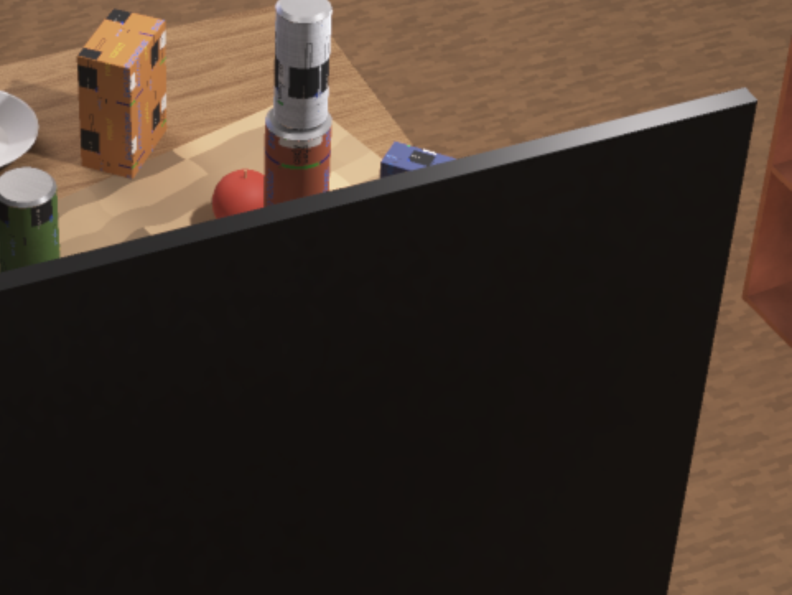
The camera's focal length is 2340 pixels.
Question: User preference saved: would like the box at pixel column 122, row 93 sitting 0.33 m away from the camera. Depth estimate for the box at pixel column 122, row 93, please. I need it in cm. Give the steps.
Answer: Real size ≈ 18.6 cm
Edge pixels: (121, 10), (121, 175)
Size in the image = 175 - 10 = 165 px
Distance = focal length × real size / size in the image = 2340 × 18.6 / 165 = 263.8 cm
